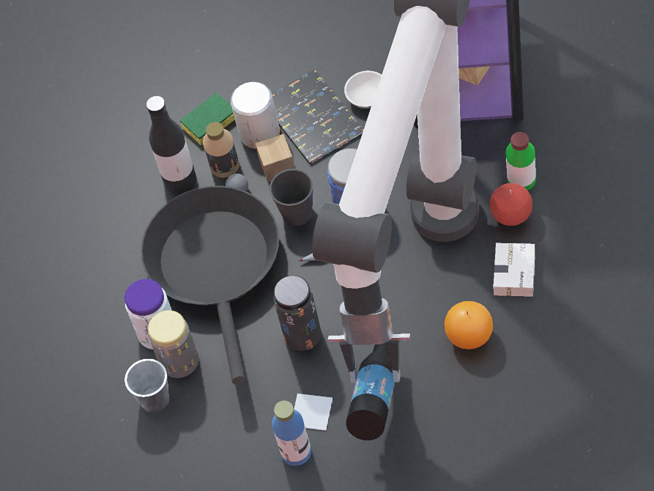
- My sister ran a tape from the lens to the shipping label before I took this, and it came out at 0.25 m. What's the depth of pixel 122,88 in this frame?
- The depth of pixel 122,88 is 3.45 m.
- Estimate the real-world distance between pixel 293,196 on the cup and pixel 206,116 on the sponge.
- Measured in 3D, the distance from pixel 293,196 on the cup to pixel 206,116 on the sponge is 0.24 m.
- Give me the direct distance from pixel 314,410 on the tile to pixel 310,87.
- The 3D distance between pixel 314,410 on the tile and pixel 310,87 comes to 0.65 m.
